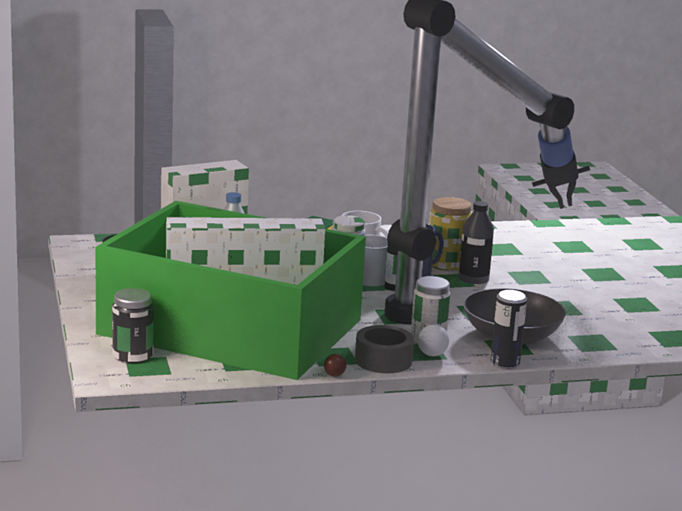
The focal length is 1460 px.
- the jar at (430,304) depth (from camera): 2.65 metres
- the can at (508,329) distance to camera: 2.58 metres
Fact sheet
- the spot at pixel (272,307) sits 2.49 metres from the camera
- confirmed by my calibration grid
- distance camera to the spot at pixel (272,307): 2.49 metres
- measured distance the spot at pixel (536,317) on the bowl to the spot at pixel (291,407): 1.63 metres
